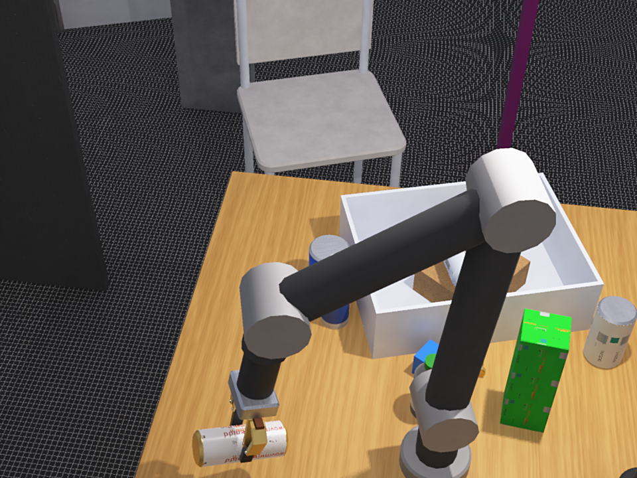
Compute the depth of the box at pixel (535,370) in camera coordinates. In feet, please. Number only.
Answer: 4.7
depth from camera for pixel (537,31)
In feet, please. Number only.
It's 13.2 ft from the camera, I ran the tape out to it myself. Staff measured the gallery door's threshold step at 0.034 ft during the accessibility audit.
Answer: 13.2
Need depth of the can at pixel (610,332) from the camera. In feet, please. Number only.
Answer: 5.1
